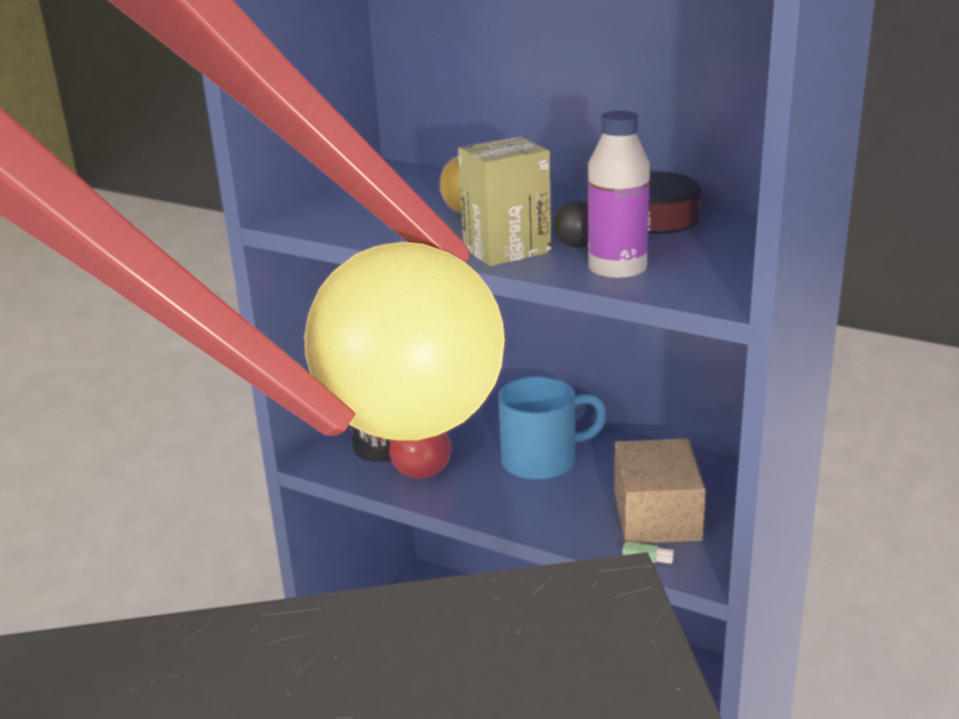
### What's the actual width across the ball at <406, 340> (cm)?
3.8

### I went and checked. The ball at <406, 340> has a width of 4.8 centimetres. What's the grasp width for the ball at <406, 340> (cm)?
4.8

